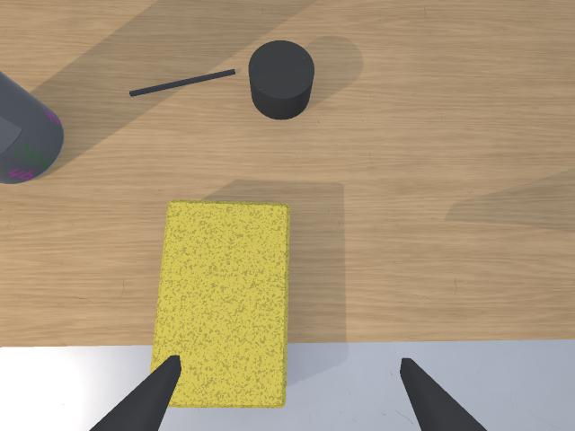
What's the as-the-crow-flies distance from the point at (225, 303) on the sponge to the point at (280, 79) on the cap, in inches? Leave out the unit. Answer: 5
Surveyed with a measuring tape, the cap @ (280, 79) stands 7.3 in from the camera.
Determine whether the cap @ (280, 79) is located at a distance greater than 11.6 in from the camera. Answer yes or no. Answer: no
